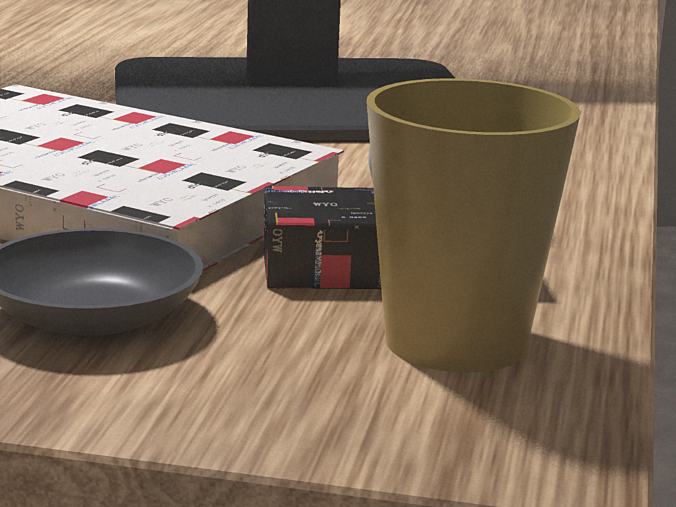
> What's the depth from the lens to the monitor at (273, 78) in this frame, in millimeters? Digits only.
984
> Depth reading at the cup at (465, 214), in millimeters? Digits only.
588
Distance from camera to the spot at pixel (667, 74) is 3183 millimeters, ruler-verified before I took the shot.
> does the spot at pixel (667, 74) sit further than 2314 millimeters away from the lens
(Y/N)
Y.
